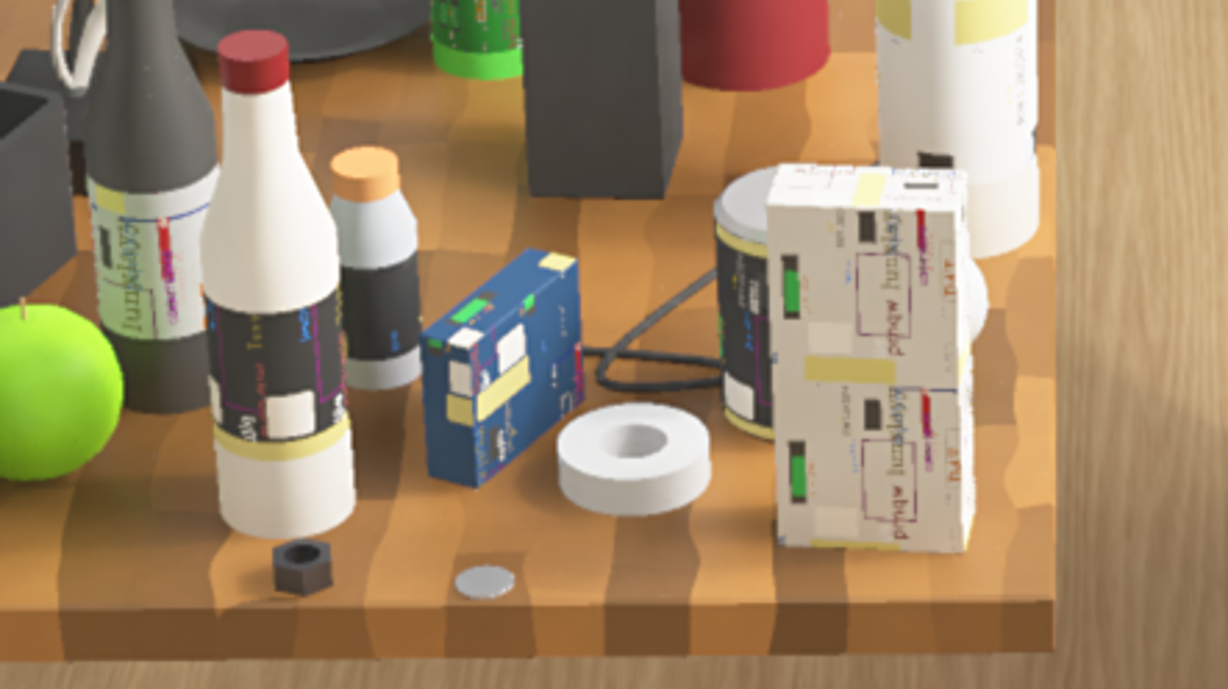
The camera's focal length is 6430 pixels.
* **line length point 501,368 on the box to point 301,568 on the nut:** 0.14 m
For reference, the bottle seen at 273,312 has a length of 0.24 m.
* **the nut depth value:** 2.86 m
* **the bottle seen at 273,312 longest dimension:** 0.24 m
